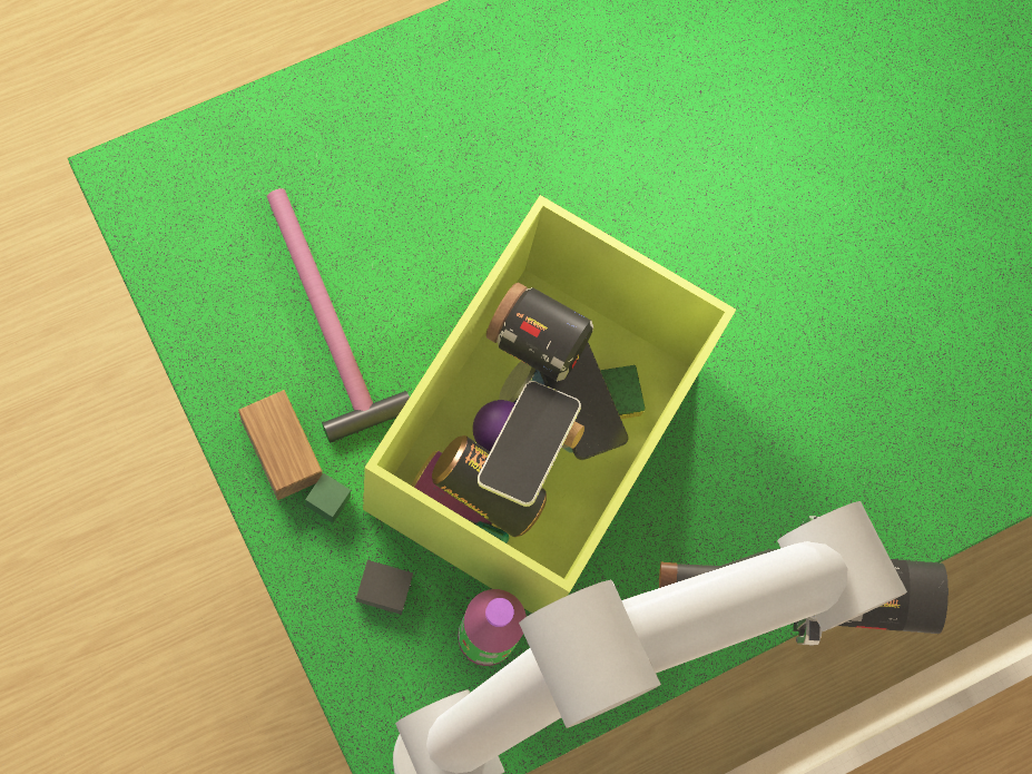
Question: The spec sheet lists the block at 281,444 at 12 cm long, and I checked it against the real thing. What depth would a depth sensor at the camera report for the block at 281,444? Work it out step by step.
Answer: True size: about 12.0 cm (as stated)
Opposite edges: (260, 399), (301, 489)
Size in the image = sqrt((301 - 260)^2 + (489 - 399)^2) = 99 px
Focal length: about 1760 px
Depth = focal length * true size / size in the image = 1760 * 12.0 / 99 = 213.3 cm
